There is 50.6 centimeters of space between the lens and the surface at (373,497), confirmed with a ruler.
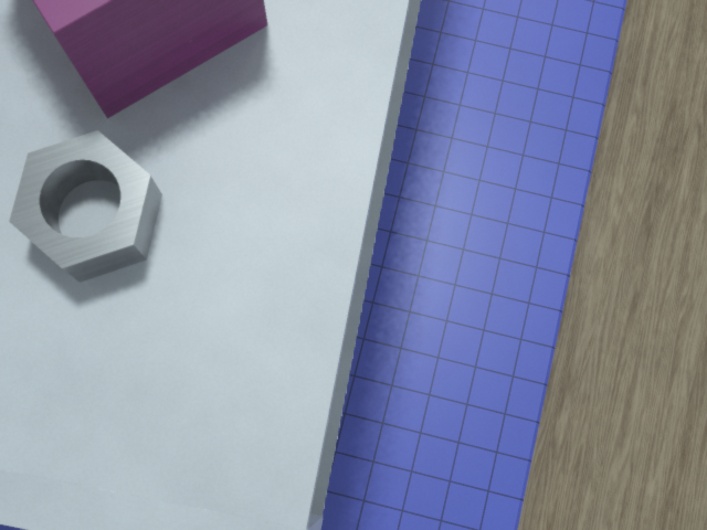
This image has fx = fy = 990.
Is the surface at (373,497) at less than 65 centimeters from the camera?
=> yes
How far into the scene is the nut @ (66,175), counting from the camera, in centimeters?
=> 31
